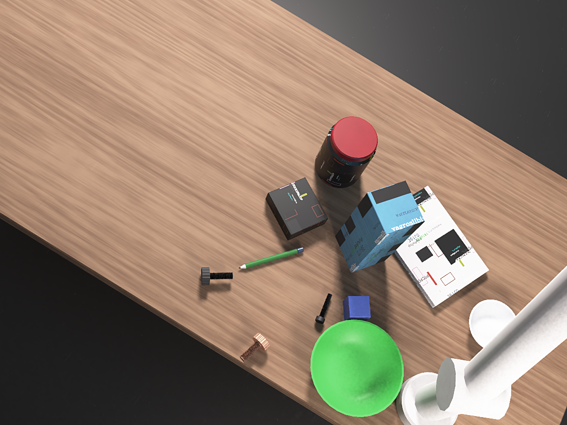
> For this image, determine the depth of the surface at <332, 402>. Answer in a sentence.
The surface at <332, 402> sits about 115.3 cm away.
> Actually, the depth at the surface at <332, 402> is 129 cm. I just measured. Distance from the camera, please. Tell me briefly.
Depth: 129 cm.
